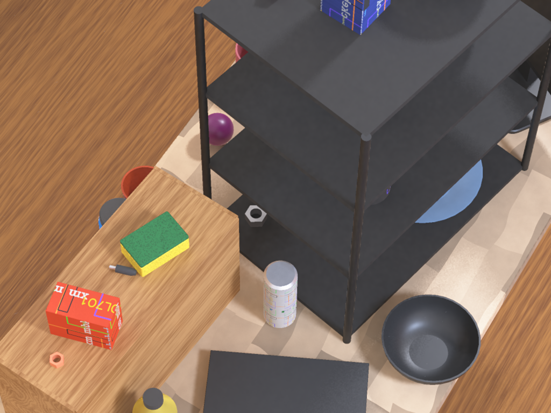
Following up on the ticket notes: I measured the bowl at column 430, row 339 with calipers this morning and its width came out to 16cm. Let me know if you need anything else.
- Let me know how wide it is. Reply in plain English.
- 16cm
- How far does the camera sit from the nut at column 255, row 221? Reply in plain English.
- That's 288cm.
